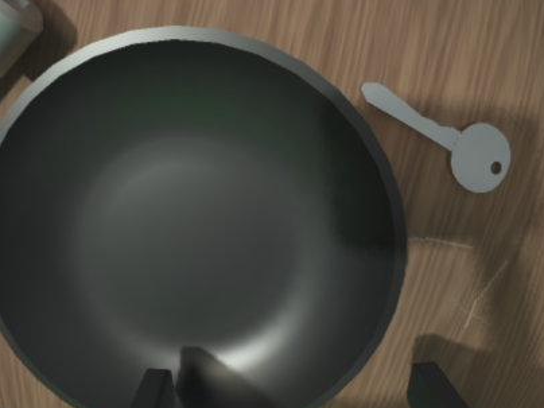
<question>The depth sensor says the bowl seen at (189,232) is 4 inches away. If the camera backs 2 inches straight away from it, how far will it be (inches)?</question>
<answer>6 inches</answer>
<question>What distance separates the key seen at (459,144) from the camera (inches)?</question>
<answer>4 inches</answer>
